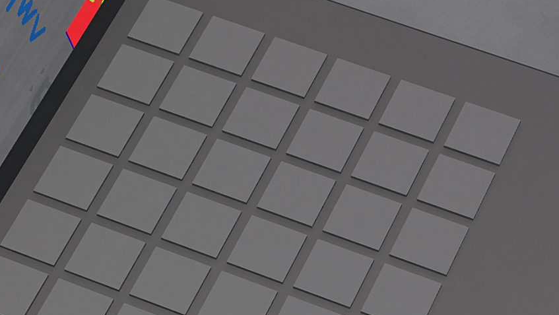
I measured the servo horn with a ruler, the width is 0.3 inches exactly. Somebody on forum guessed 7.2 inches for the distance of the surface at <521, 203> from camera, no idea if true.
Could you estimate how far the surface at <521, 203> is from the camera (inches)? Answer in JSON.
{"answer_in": 24.8}
